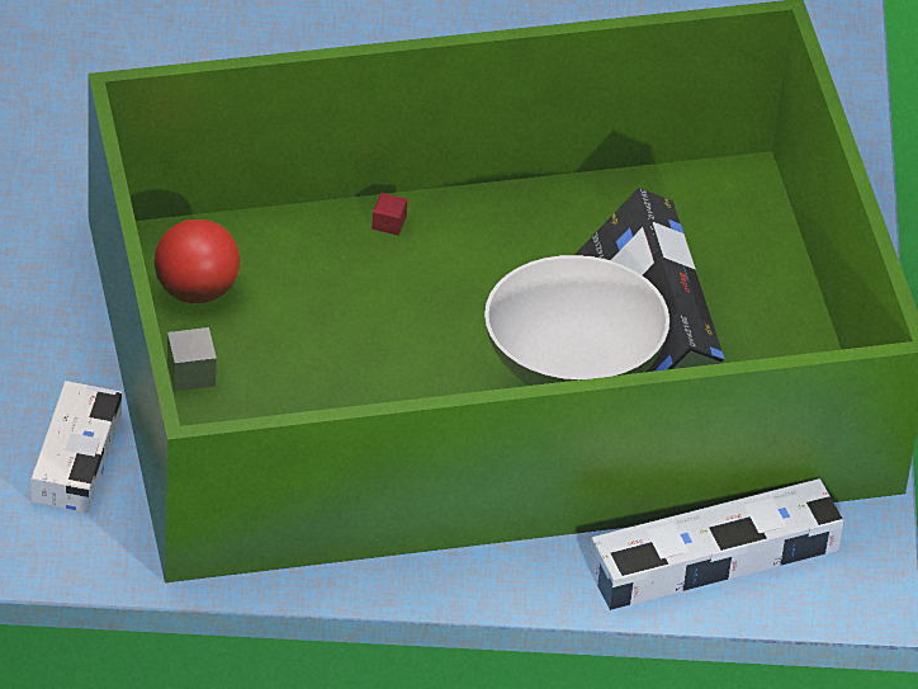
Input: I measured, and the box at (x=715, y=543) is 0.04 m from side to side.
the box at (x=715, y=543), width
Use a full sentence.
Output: The width of the box at (x=715, y=543) is 0.04 m.
